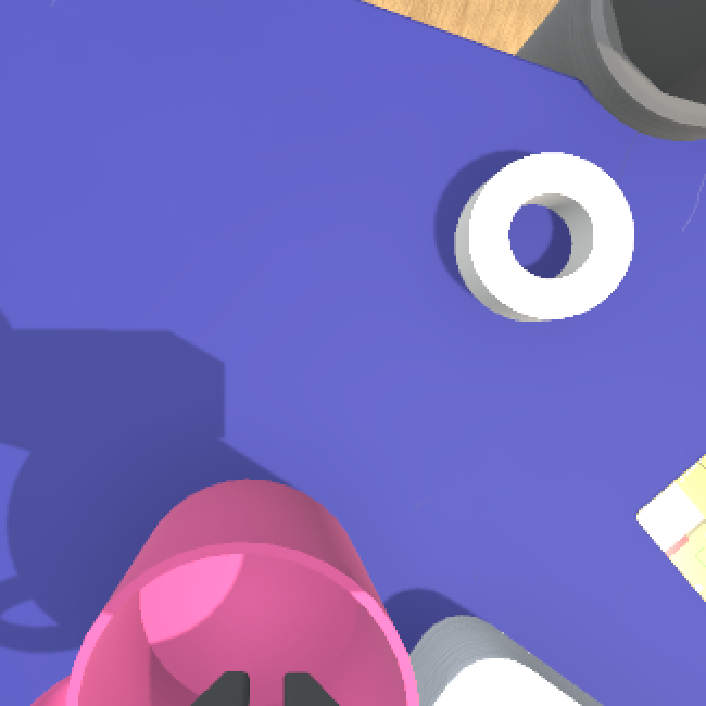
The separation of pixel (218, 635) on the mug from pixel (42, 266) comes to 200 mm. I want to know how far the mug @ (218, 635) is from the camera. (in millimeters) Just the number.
334
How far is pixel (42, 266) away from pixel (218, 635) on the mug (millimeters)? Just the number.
200
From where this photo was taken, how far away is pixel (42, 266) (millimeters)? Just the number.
331
